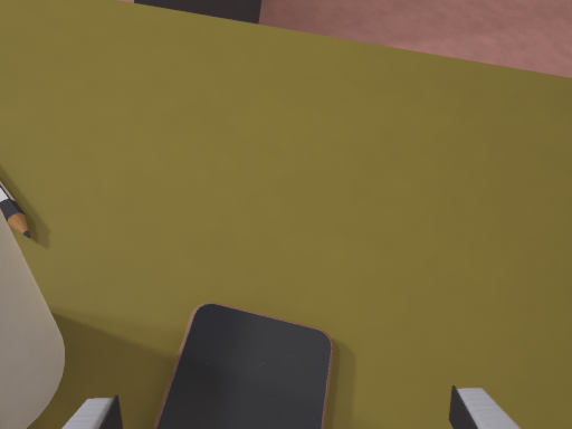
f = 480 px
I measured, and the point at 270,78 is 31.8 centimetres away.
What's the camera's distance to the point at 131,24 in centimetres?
32.8 centimetres

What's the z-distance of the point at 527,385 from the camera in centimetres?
21.6 centimetres

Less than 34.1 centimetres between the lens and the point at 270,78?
yes

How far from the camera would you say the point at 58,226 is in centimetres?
22.3 centimetres

